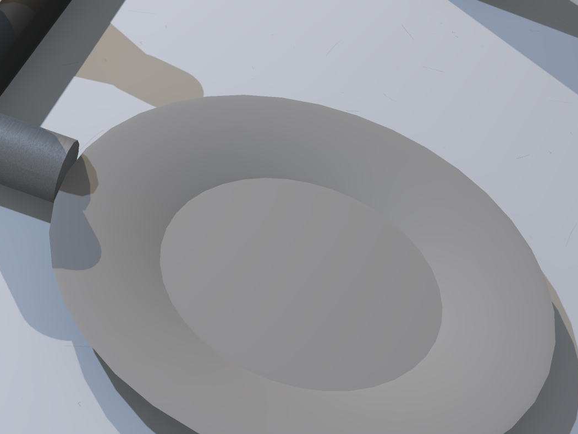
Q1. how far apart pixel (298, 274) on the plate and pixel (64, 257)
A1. 9.6 centimeters

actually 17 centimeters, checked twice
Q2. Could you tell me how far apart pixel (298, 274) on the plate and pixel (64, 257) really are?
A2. 17 centimeters

